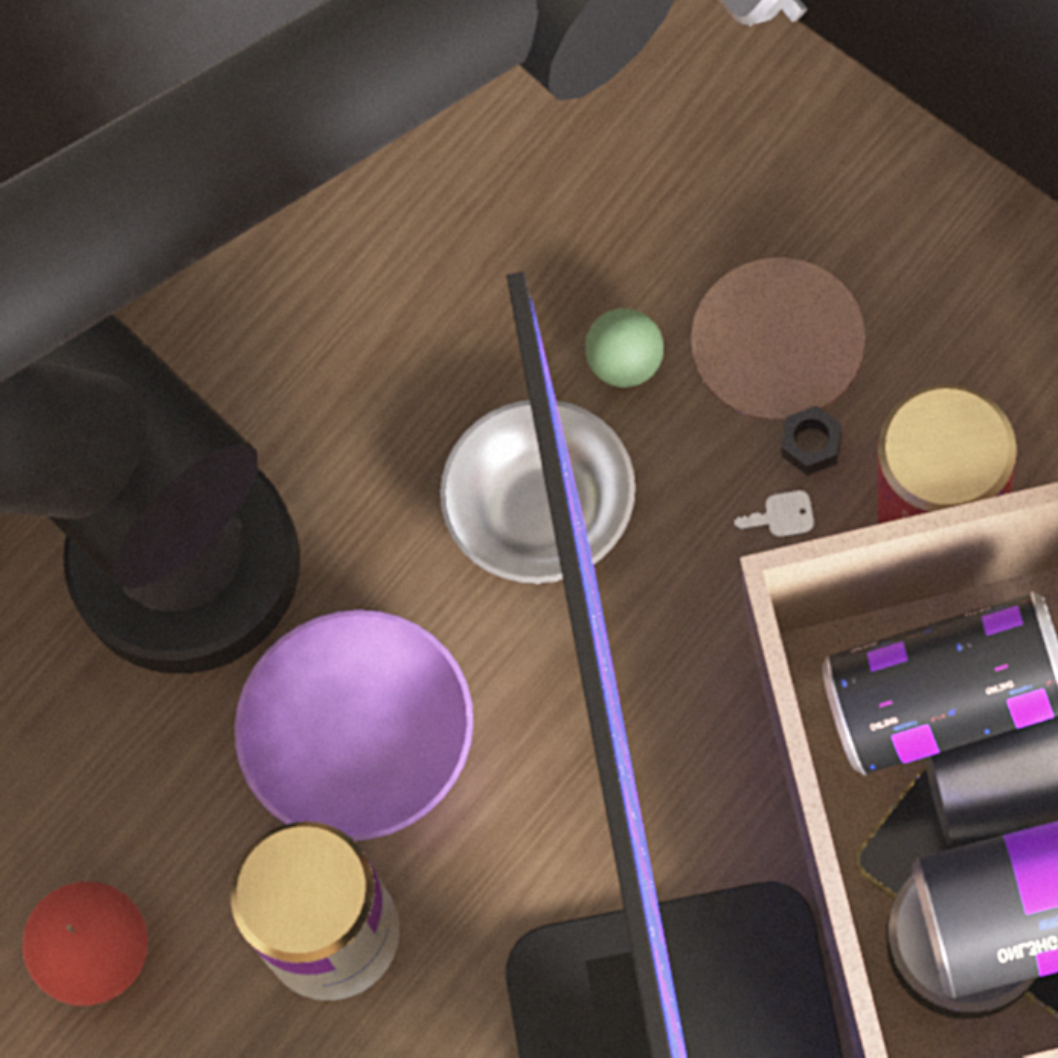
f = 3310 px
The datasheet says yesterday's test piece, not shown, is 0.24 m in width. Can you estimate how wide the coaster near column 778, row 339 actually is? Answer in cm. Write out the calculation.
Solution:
Depth ≈ 191.2 cm
Edges: (692, 339), (863, 339)
Apparent size = 863 − 692 = 171 px
True size = depth × apparent size ÷ focal length = 191.2 × 171 ÷ 3310 = 9.9 cm
